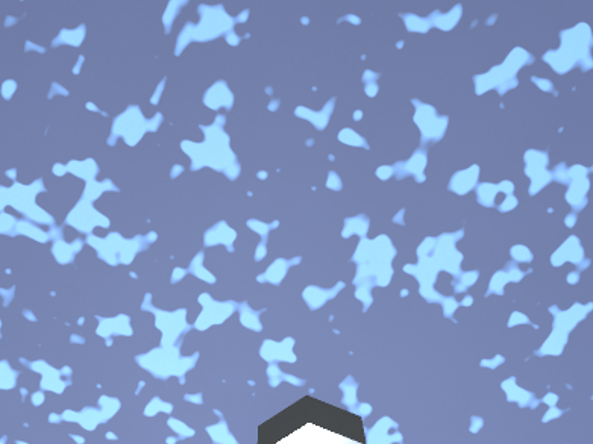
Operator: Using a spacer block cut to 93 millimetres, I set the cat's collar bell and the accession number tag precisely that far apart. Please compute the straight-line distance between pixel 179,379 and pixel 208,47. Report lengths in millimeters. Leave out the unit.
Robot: 79
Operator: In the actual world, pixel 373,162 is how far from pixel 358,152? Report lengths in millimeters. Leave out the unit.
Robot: 4
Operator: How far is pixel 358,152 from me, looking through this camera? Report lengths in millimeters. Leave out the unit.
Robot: 186
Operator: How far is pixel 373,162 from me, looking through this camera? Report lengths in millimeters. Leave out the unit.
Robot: 187
